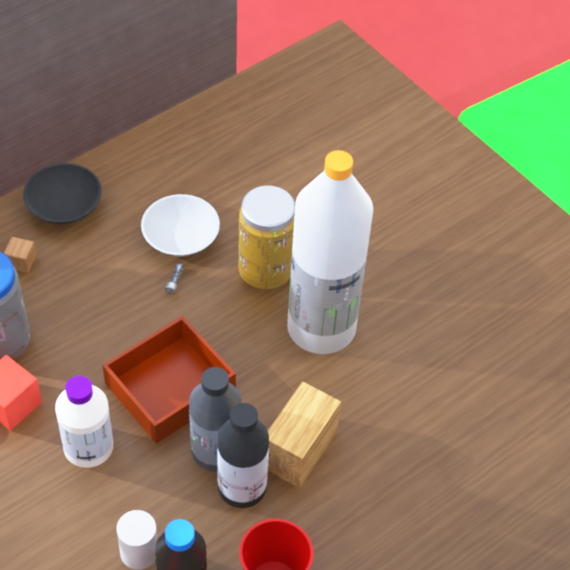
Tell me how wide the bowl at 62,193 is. 0.1 meters.
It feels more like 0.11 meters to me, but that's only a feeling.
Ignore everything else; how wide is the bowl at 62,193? 0.1 meters.
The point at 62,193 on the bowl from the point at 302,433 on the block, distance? 0.53 meters.
